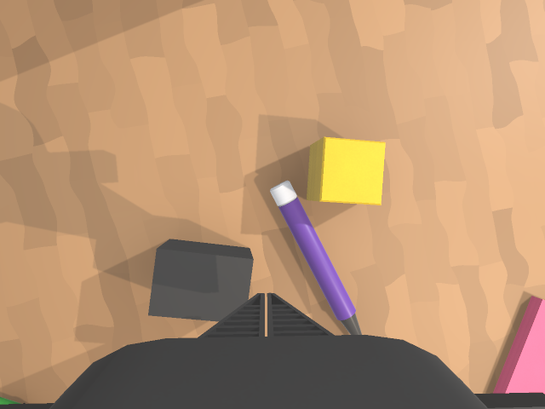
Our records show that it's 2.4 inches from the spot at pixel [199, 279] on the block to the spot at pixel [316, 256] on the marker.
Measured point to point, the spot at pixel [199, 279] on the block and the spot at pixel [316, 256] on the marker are 2.4 inches apart.
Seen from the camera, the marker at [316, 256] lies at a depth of 7 inches.
